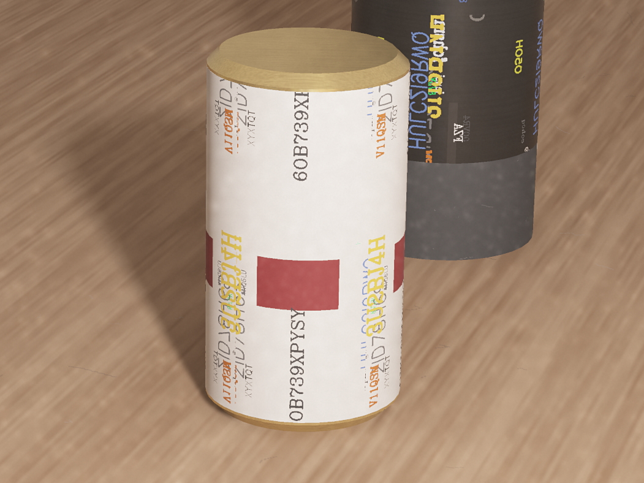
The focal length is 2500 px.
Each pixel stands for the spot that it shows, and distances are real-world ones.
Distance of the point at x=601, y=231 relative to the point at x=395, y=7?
13.7 cm

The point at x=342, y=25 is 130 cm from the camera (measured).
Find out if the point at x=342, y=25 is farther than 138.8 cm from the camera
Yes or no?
no

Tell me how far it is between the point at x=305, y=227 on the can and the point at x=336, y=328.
3.6 cm

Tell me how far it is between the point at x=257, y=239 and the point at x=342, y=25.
53.4 cm

